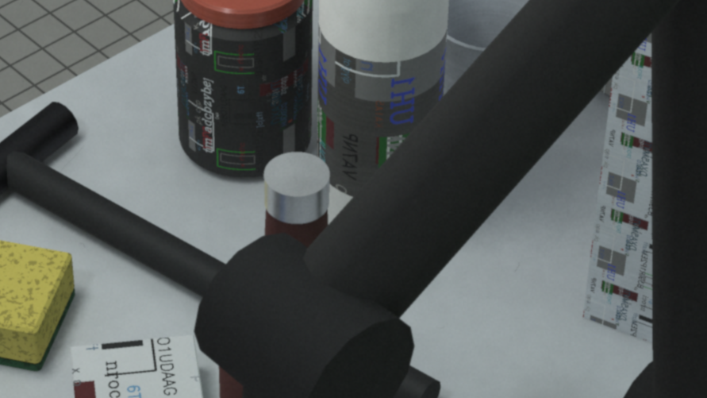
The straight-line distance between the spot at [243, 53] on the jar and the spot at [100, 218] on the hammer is 135 millimetres.
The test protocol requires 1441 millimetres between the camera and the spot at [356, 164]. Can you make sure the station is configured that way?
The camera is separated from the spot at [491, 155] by 862 millimetres.
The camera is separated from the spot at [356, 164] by 1429 millimetres.
